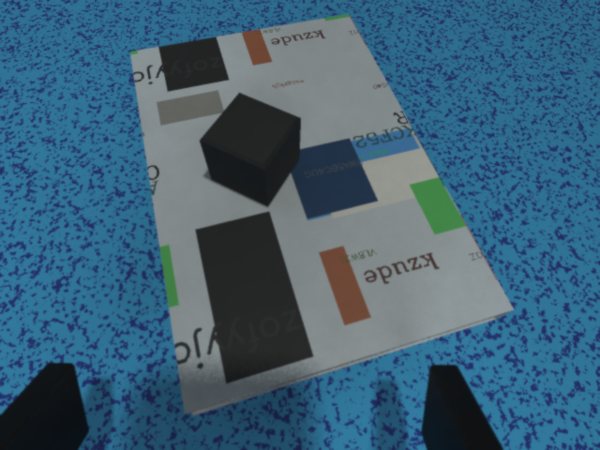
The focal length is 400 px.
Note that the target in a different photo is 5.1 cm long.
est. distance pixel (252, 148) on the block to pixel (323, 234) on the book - 4.3 cm
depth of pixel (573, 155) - 19.1 cm
